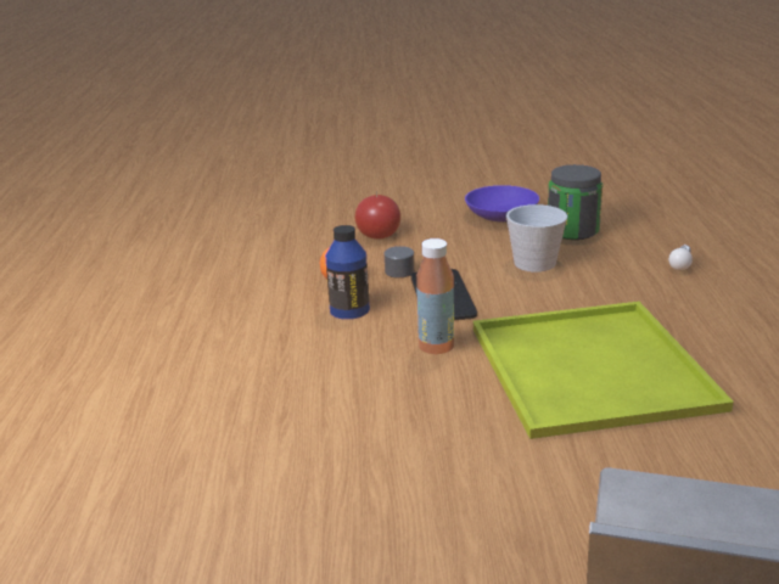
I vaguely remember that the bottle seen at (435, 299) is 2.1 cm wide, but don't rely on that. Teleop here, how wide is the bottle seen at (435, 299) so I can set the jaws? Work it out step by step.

Depth ≈ 109.2 cm
Endpoints: (418, 296), (453, 296)
Apparent size = 453 − 418 = 35 px
Focal length ≈ 870 px
Actual size = depth × apparent size ÷ focal length = 109.2 × 35 ÷ 870 = 4.4 cm
